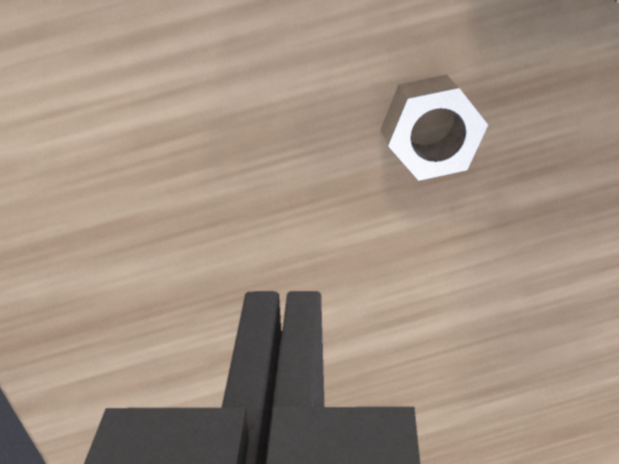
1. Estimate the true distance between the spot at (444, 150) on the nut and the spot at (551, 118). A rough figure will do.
My estimate is 4 centimetres.
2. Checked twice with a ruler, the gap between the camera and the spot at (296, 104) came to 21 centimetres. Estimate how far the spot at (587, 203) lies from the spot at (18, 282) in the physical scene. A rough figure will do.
It comes to 17 centimetres.
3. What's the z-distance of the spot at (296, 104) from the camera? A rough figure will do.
The answer is 21 centimetres.
